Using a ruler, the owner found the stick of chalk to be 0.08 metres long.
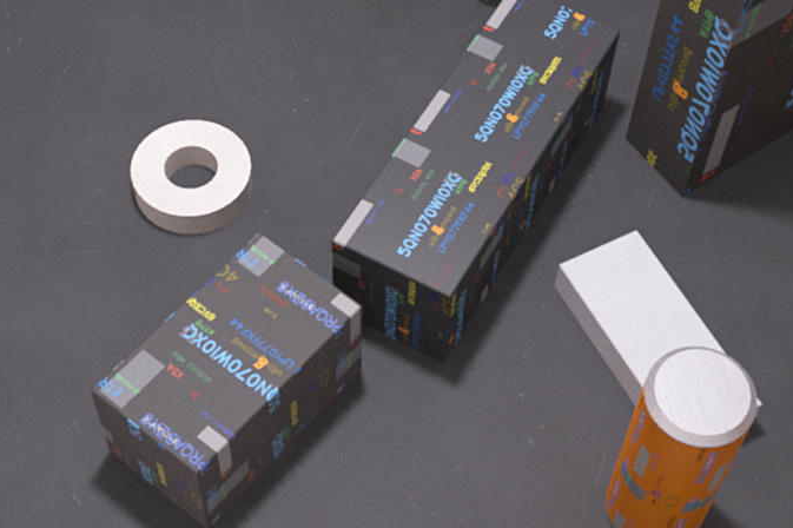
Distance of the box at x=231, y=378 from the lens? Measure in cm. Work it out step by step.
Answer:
True size ~ 14.1 cm
Endpoints: (137, 472), (323, 278)
Size in pixels = sqrt((323 - 137)**2 + (472 - 278)**2) = 269 px
Focal length ~ 1500 px
Depth = focal length * true size / size in pixels = 1500 * 14.1 / 269 = 78.6 cm
